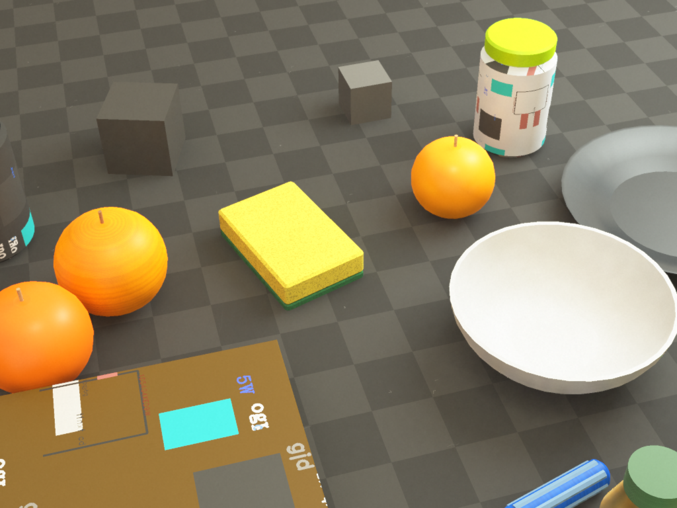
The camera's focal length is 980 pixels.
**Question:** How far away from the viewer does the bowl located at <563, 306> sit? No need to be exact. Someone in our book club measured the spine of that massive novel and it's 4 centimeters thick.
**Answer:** Roughly 72 centimeters from the viewpoint.

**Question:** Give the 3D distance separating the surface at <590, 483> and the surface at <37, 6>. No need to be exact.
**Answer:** It's about 80 centimeters.

